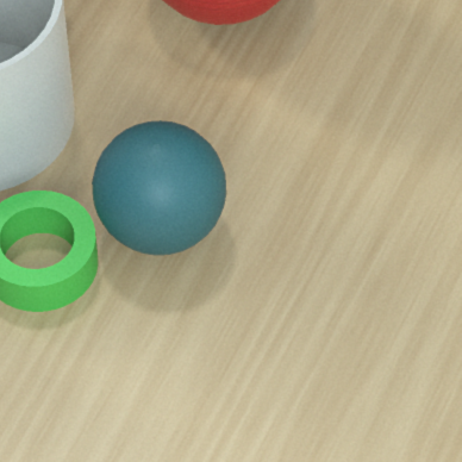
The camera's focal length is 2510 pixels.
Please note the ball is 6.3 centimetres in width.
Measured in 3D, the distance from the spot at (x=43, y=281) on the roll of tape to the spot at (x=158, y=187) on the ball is 7.2 centimetres.
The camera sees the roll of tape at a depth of 118.6 centimetres.
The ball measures 6.3 centimetres across.
